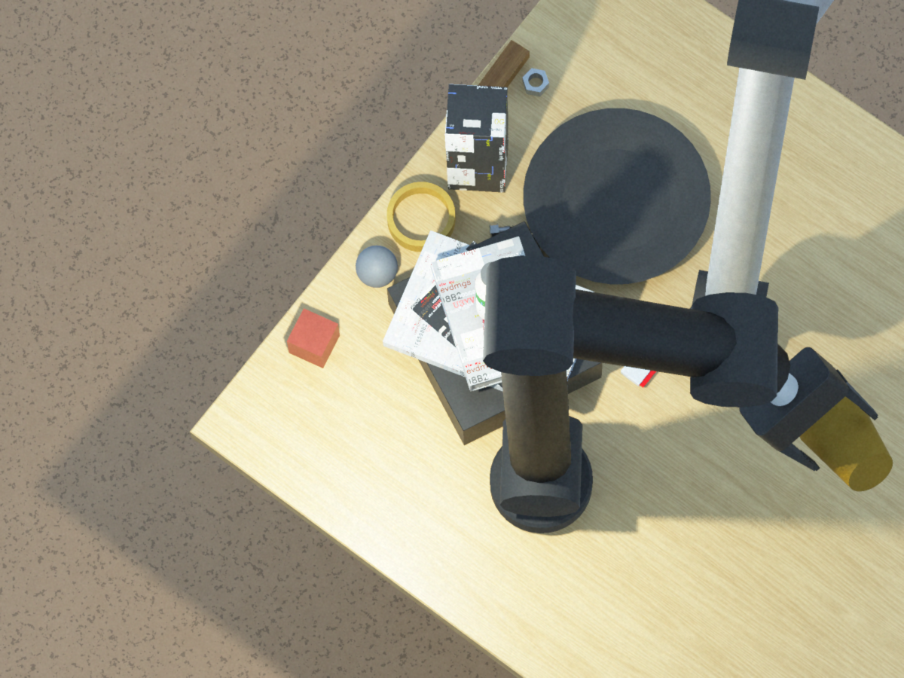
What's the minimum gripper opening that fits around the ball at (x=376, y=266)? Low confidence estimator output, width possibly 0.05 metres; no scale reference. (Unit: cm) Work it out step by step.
Depth: about 526.7 cm
Edge pixels: (355, 266), (397, 266)
Apparent span = 397 - 355 = 42 px
Focal length: about 3960 px
Real span = depth * apparent span / focal length = 526.7 * 42 / 3960 = 5.6 cm
